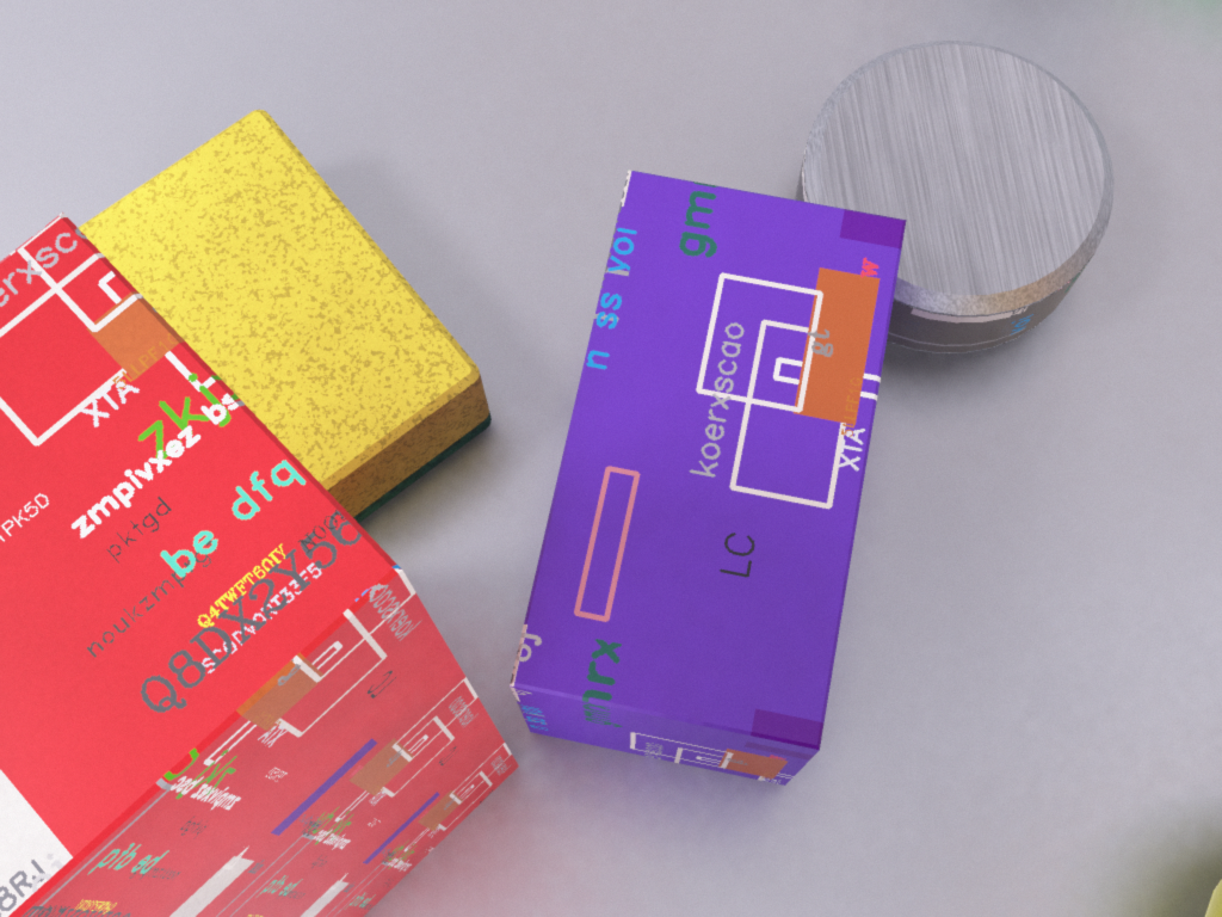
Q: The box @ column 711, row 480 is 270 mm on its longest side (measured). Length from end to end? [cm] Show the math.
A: Physical span ≈ 27.0 cm (given)
No estimate is needed, so the answer is 27.0 cm.
